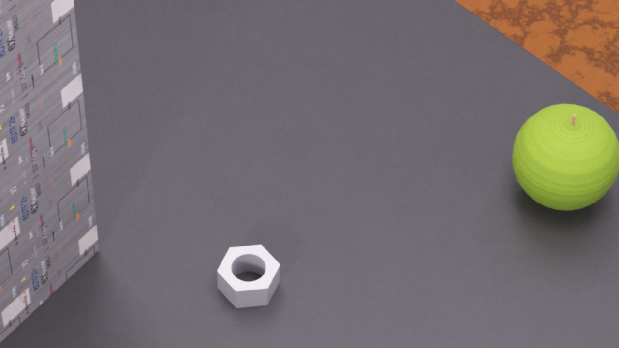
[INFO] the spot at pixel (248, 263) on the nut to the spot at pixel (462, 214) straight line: 0.17 meters
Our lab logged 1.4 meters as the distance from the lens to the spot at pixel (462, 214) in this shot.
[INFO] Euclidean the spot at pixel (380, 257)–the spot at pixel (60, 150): 0.26 meters
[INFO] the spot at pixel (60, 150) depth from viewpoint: 1.25 meters
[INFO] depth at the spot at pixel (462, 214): 1.4 meters
